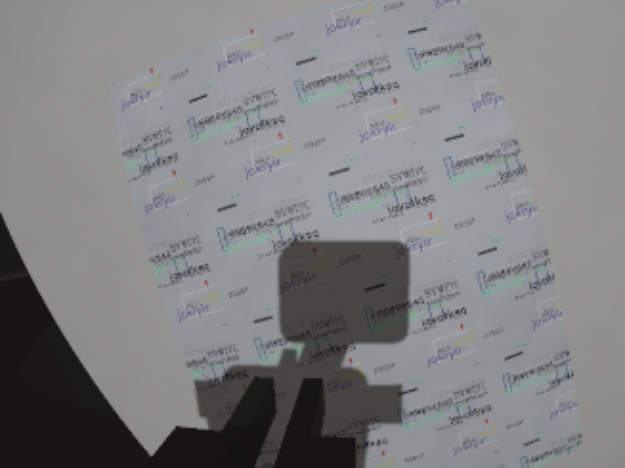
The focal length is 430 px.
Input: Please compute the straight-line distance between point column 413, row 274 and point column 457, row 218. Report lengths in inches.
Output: Approximately 1.4 inches.
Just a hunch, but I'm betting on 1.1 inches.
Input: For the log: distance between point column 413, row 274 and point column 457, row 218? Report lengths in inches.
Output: Approximately 1.4 inches.
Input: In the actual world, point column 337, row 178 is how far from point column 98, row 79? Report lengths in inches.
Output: Approximately 6.2 inches.
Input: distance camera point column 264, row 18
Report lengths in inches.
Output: Approximately 8.5 inches.
